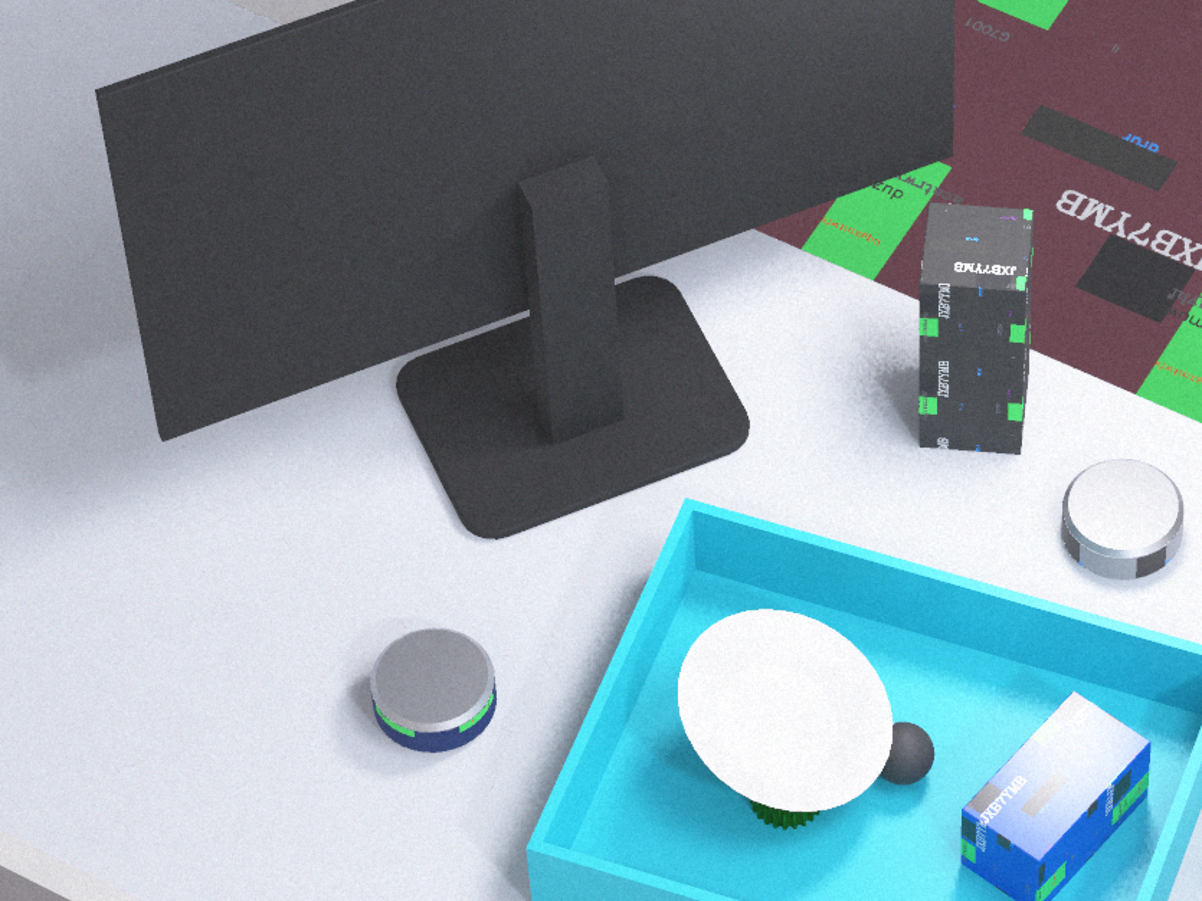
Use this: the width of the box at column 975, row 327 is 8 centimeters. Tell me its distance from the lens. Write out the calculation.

Actual size = 8.0 cm (as stated)
Edges: (920, 327), (1029, 330)
Size in the image = sqrt((1029 - 920)**2 + (330 - 327)**2) = 109 px
Focal length ~ 5460 px
Distance from the camera = focal length * actual size / size in the image = 5460 * 8.0 / 109 = 400.7 cm
